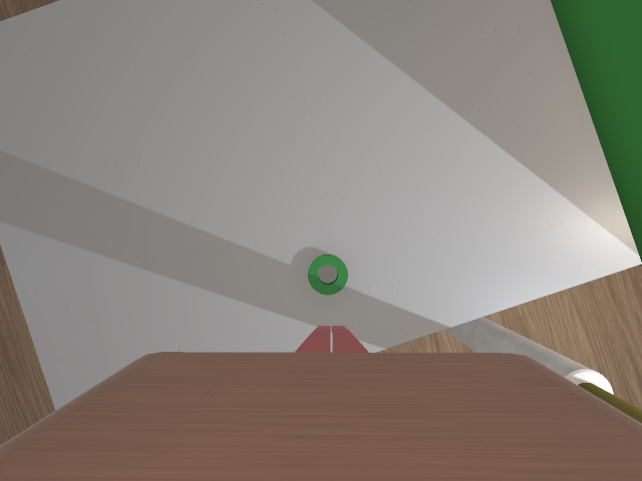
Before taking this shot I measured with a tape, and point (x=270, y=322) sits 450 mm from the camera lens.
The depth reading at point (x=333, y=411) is 55 mm.
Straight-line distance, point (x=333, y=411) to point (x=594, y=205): 601 mm.
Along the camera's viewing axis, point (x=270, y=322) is 450 mm out.
